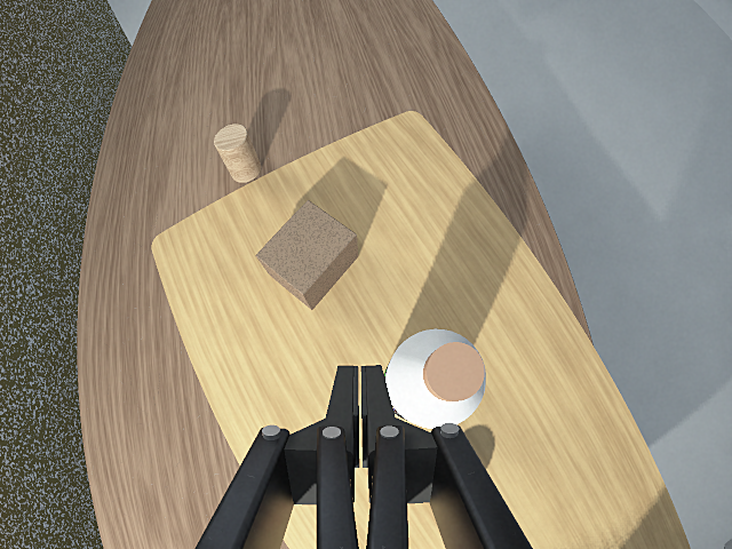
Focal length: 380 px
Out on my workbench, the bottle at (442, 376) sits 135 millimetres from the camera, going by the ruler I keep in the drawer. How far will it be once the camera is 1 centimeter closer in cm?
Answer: It works out to 12.5 centimeters.
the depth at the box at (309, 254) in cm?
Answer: That's 24.7 centimeters.
